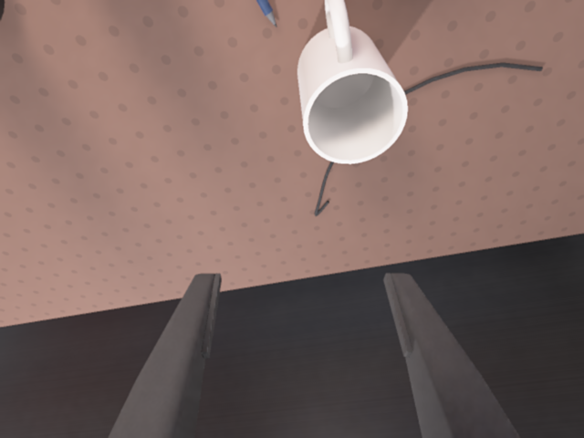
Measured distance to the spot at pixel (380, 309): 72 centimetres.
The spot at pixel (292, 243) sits 51 centimetres from the camera.
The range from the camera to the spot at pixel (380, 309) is 72 centimetres.
